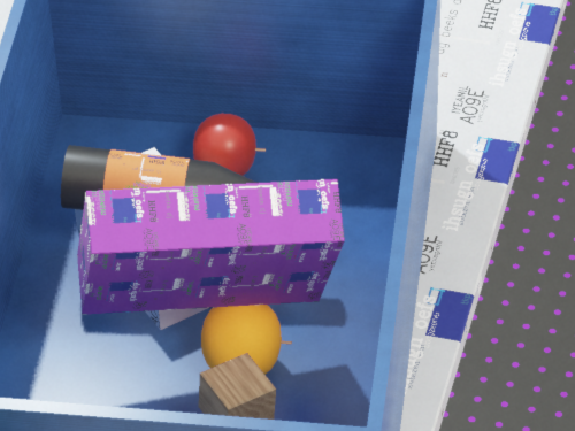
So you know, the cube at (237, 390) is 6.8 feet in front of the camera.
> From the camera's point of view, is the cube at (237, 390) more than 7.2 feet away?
nope
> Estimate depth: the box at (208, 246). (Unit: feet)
roughly 6.7 feet
